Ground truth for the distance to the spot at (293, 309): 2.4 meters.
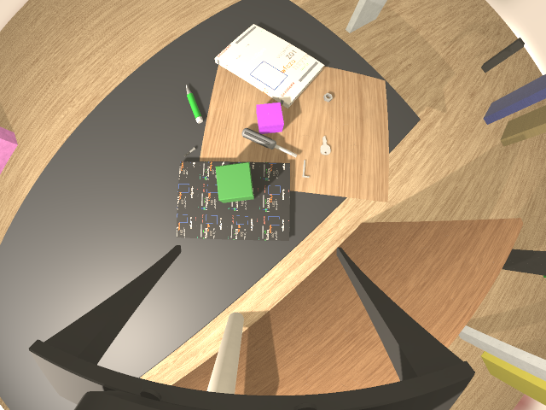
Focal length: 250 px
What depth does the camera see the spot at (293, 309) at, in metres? 2.4 meters
